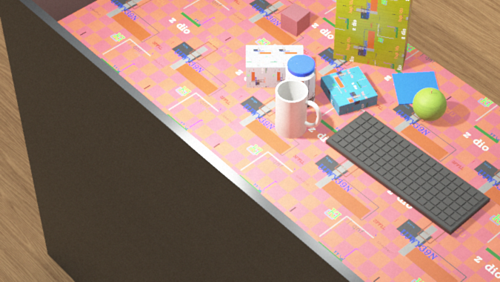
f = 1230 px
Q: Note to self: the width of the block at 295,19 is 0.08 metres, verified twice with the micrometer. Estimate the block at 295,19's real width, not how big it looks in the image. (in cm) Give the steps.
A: Physical size = 8.0 cm (as stated)
So the width is 8.0 cm.
